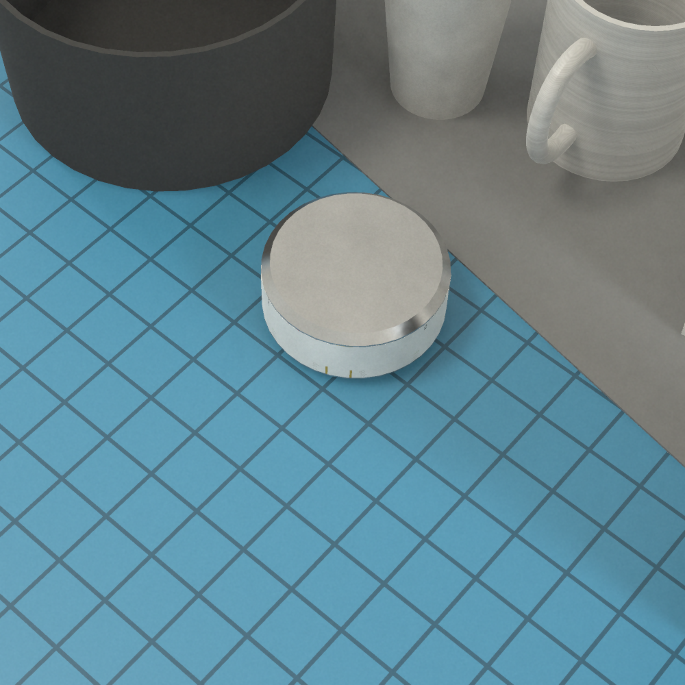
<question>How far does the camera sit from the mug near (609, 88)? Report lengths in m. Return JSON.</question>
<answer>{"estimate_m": 0.674}</answer>
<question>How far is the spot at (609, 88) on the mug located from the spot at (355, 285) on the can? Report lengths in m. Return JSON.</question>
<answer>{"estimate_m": 0.15}</answer>
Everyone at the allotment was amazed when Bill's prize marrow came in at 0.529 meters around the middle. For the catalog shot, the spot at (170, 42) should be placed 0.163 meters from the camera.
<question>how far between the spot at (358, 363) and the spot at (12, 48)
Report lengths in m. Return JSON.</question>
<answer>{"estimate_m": 0.216}</answer>
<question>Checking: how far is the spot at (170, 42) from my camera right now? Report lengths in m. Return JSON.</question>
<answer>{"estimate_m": 0.766}</answer>
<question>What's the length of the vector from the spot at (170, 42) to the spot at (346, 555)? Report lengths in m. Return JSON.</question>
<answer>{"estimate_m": 0.302}</answer>
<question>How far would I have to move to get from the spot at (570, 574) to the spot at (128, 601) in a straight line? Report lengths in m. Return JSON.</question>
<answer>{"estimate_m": 0.183}</answer>
